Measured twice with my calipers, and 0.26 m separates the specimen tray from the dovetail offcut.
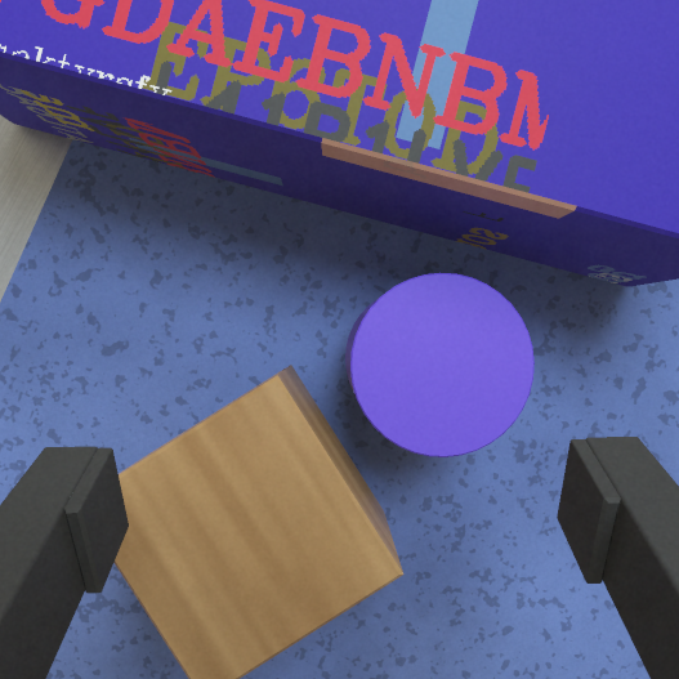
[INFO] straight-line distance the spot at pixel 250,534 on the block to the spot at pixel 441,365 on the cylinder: 0.056 m
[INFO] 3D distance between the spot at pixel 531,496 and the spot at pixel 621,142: 0.107 m
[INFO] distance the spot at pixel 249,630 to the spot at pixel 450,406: 0.065 m
